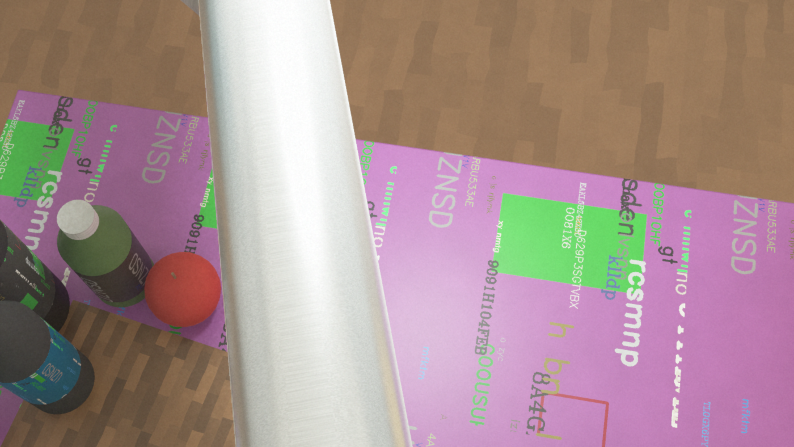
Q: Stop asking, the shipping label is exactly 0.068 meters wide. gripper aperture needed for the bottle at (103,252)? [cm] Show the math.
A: Distance ~ 83.3 cm
Opposite edges: (78, 275), (129, 228)
Apparent span = sqrt((129 - 78)**2 + (275 - 228)**2) = 69 px
Focal length ~ 990 px
Real span = distance * apparent span / focal length = 83.3 * 69 / 990 = 5.8 cm
